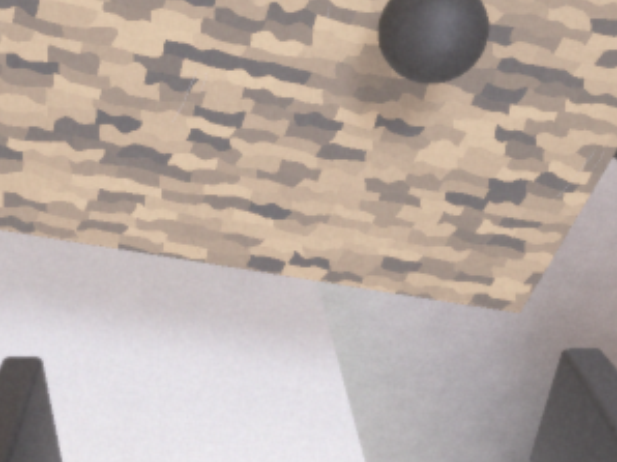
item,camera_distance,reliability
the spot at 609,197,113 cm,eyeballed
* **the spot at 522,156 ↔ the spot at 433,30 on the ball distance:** 15 cm
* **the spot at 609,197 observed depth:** 130 cm
